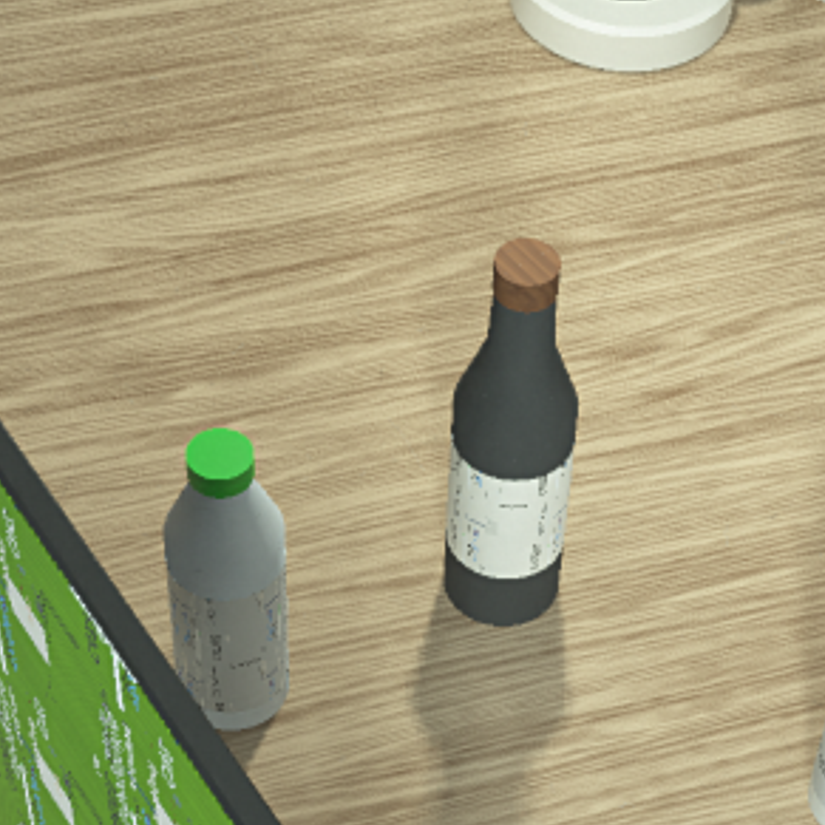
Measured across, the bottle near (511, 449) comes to 0.058 m.
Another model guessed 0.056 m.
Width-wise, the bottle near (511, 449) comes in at 0.058 m.
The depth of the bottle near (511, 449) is 1.163 m.
